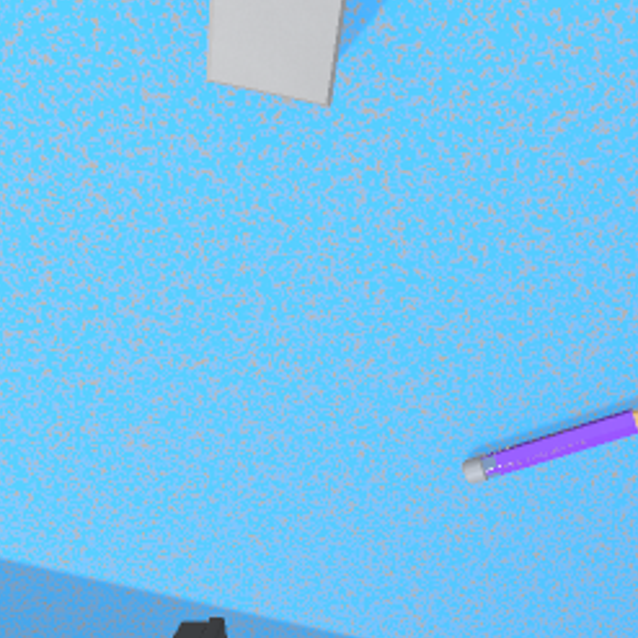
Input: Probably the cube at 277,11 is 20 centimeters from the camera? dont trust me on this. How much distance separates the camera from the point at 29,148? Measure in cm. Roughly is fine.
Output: About 29 centimeters
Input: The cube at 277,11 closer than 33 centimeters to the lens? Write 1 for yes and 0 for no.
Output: 1
